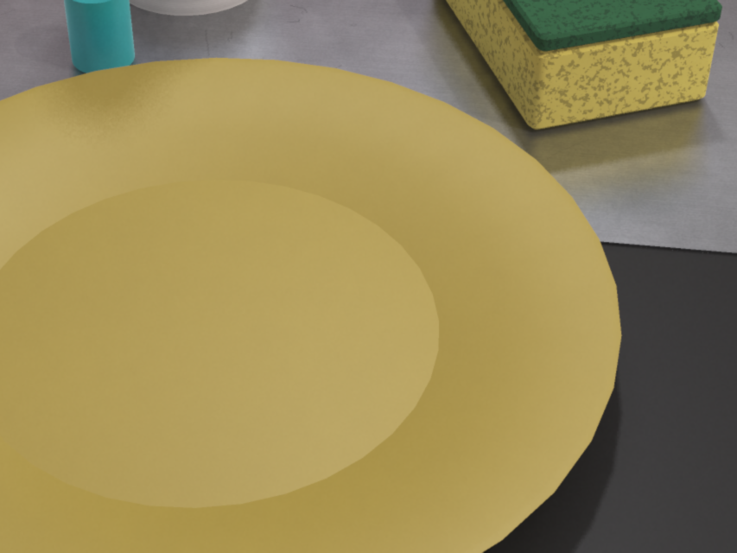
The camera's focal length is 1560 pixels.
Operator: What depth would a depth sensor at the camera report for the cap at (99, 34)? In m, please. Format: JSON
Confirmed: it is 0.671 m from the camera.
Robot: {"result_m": 0.671}
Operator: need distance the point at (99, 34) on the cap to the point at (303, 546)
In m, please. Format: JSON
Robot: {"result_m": 0.287}
